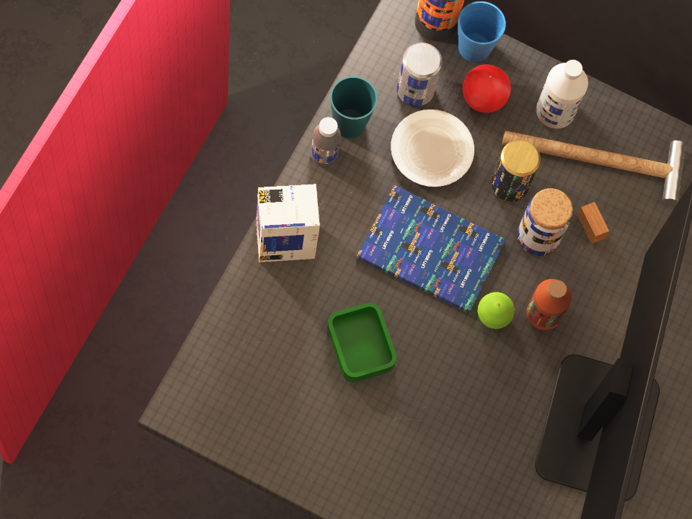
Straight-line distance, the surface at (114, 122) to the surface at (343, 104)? 0.43m
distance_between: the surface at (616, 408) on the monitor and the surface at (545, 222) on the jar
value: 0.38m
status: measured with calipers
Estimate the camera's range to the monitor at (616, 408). 3.07m
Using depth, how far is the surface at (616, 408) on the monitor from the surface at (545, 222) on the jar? 0.38m
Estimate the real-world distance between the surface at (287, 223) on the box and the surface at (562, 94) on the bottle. 0.57m
